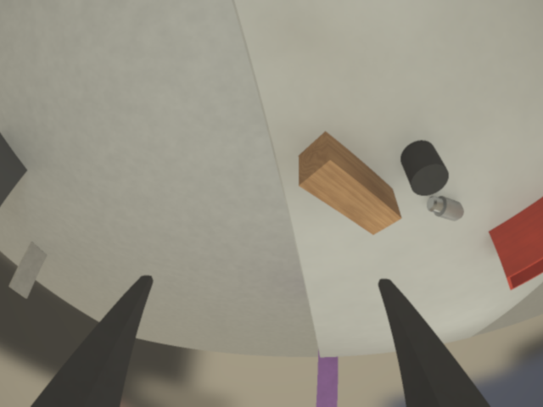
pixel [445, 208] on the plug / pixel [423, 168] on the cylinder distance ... 3.1 inches
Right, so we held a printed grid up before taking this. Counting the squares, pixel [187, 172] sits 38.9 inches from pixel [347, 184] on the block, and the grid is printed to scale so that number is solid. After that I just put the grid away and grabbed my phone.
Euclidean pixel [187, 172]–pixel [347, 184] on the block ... 38.9 inches
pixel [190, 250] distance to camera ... 61.1 inches
